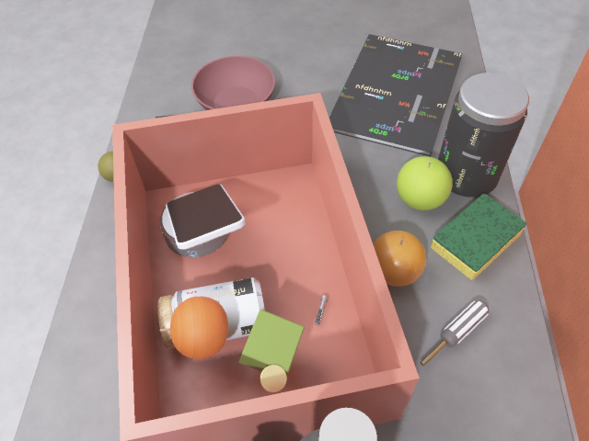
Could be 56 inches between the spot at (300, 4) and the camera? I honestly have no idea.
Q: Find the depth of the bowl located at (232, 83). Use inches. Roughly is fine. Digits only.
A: 35
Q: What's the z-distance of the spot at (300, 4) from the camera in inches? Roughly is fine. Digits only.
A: 41
